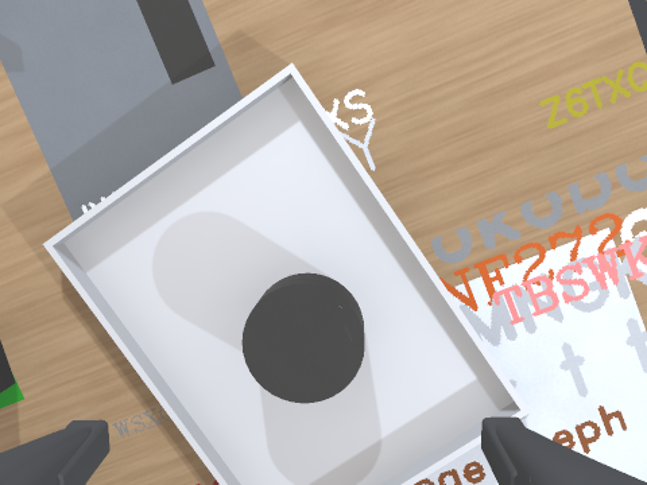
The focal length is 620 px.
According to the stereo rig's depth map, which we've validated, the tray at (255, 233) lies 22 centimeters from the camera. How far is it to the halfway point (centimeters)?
11 centimeters
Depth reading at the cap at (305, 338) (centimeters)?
Approx. 20.3 centimeters
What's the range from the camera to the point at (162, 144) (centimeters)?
Approx. 22.1 centimeters
